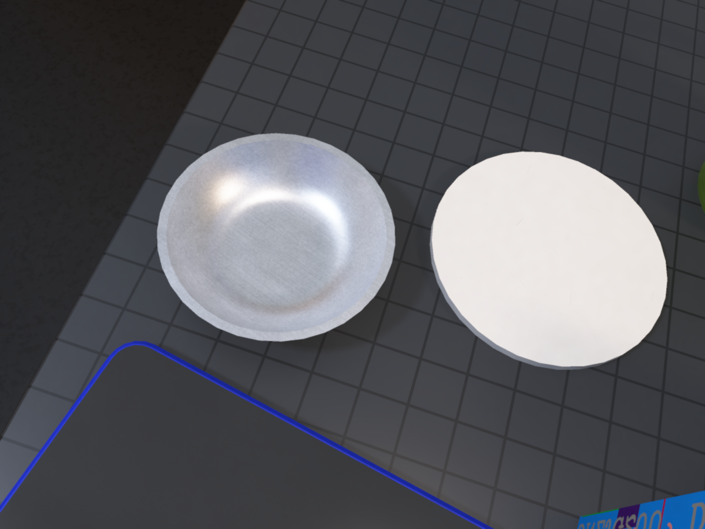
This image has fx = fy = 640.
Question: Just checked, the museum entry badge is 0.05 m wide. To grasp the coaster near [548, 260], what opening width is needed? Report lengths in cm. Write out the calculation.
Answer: Distance from the camera ≈ 24.5 cm
Edge pixels: (440, 201), (655, 320)
Span in the image = √((655 - 440)² + (320 - 201)²) = 246 px
Physical span = distance from the camera · span in the image / focal length = 24.5 · 246 / 640 = 9.4 cm
